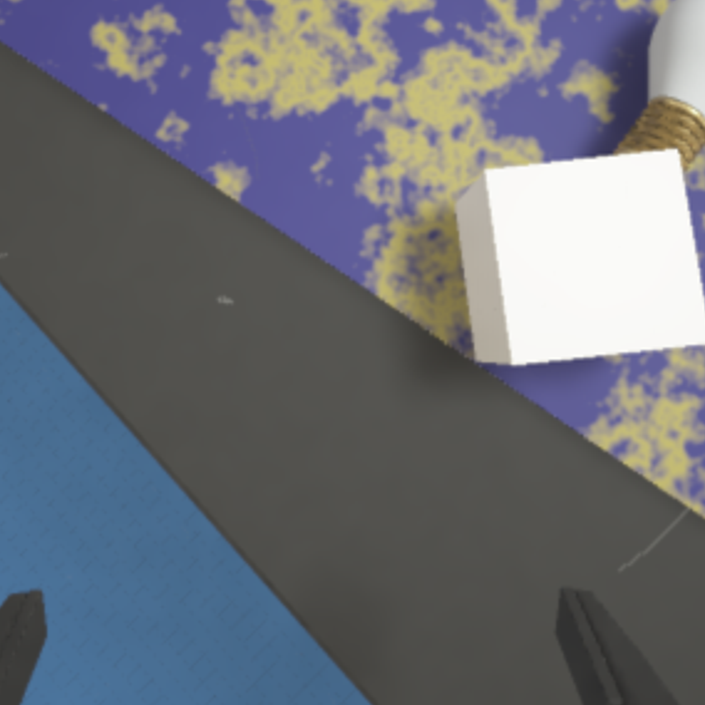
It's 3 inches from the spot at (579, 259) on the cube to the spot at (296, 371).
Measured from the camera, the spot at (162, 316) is 8 inches away.
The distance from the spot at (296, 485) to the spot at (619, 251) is 4 inches.
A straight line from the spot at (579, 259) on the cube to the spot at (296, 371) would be 3 inches long.
